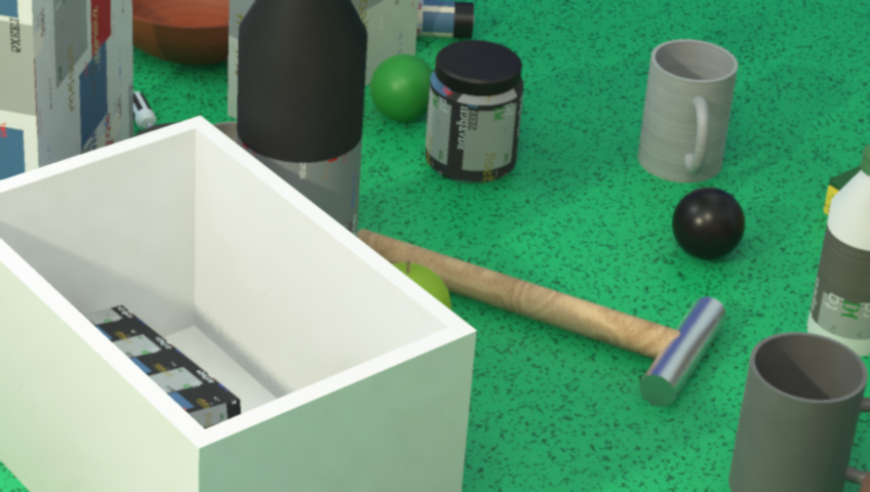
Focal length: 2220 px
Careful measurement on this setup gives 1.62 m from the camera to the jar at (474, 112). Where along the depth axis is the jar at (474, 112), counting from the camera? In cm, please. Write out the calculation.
Distance = 162.0 cm (given)
No estimate is needed, so the answer is 162.0 cm.
